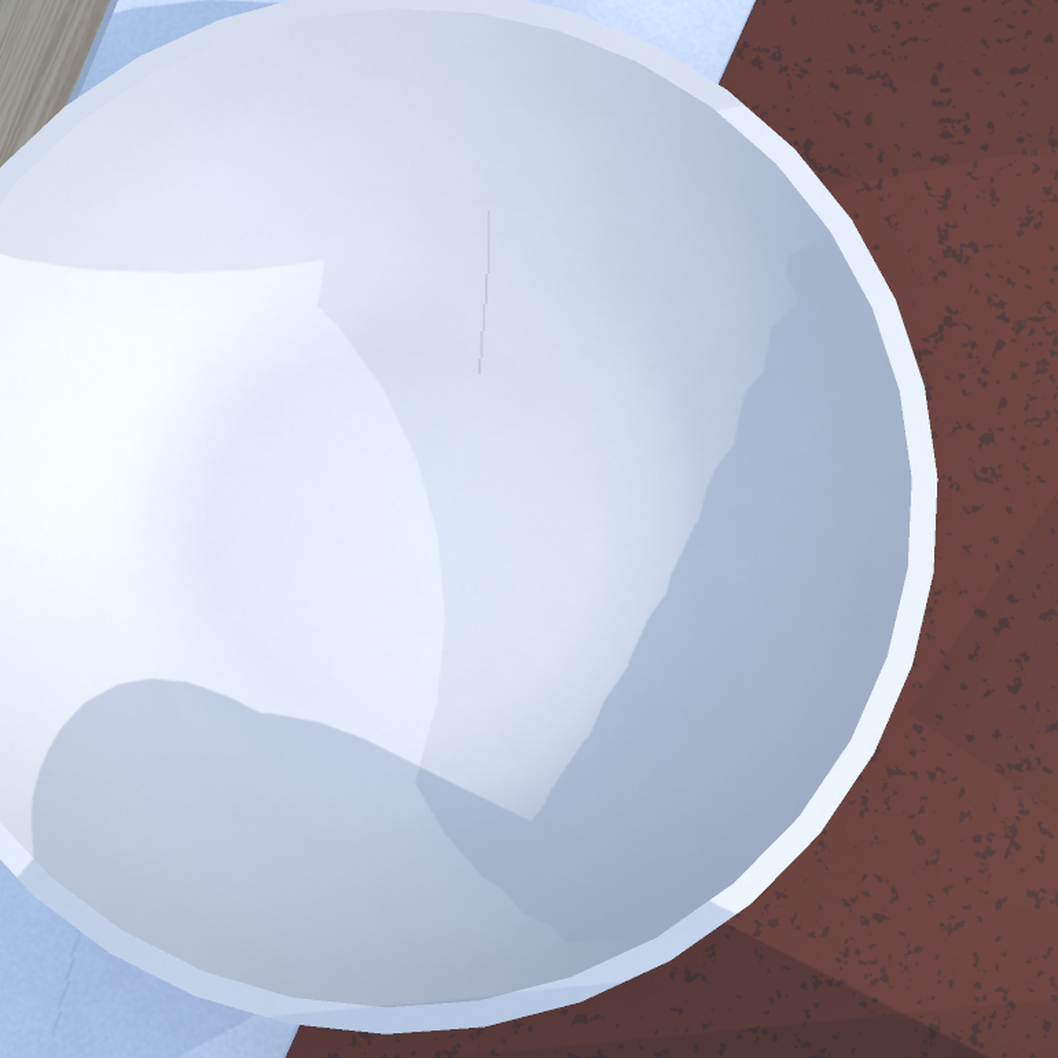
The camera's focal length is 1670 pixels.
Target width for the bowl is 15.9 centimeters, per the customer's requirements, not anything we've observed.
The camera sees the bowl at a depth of 23.4 centimeters.
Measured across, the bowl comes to 13 centimeters.
